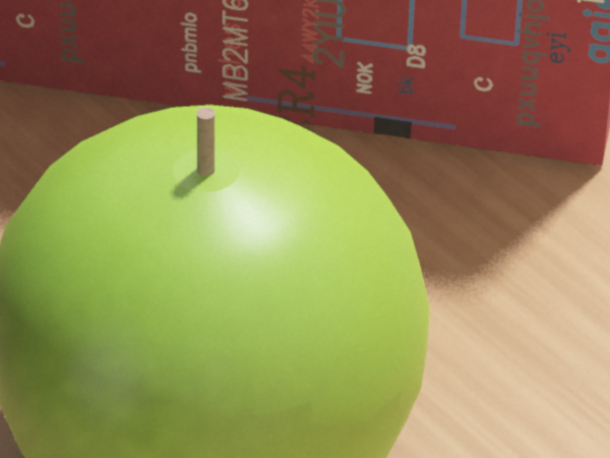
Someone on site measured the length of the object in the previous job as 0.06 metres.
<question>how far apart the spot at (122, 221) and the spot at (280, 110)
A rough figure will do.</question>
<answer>0.1 metres</answer>
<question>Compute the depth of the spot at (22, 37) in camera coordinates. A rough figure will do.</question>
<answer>0.51 metres</answer>
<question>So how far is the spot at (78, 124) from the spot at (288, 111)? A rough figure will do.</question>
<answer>0.04 metres</answer>
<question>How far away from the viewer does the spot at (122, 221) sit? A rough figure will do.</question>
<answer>0.41 metres</answer>
